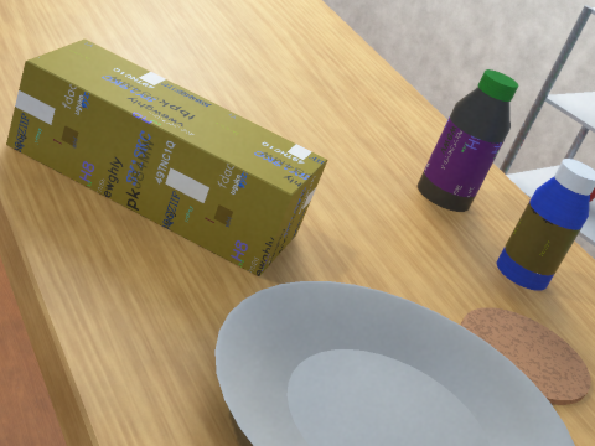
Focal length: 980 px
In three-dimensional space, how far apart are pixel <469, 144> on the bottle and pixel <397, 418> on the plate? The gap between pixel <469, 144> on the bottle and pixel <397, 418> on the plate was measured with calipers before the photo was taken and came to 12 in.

Straight-line distance, pixel <469, 144> on the bottle to pixel <397, 418> on the plate: 12 in.

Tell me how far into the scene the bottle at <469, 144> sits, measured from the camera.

The bottle at <469, 144> has a depth from the camera of 30.5 in.

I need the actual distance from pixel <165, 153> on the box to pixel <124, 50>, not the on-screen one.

The Euclidean distance from pixel <165, 153> on the box to pixel <124, 50> measures 10.7 in.

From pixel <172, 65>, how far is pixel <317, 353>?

Measured in 3D, the distance from pixel <172, 65> to pixel <317, 353> is 15.1 in.

